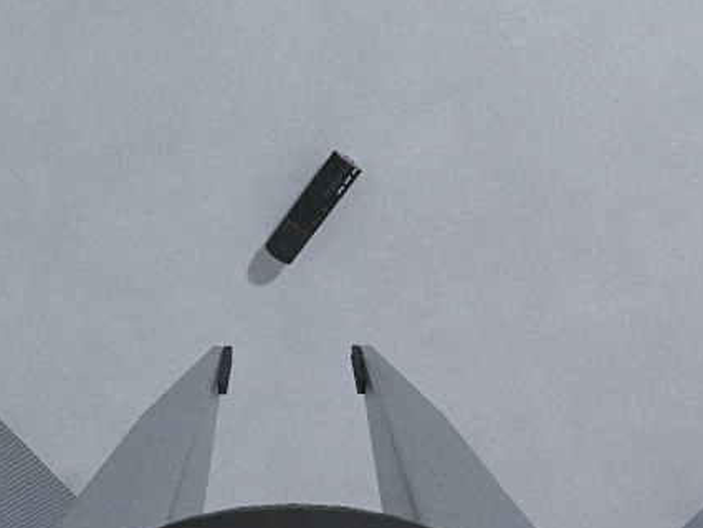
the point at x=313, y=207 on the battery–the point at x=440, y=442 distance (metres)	0.168
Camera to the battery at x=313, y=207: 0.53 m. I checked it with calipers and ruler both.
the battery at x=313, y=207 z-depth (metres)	0.53
